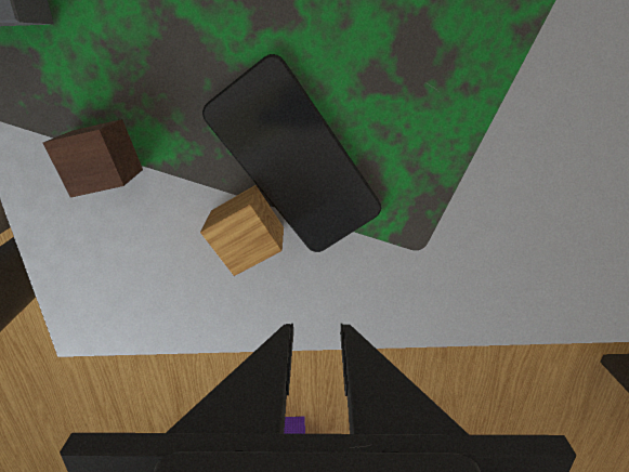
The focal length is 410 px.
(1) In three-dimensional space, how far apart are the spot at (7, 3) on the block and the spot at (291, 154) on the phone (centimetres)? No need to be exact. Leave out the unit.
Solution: 19
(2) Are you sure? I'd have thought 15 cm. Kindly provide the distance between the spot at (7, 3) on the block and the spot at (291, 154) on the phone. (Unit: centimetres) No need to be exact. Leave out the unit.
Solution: 19
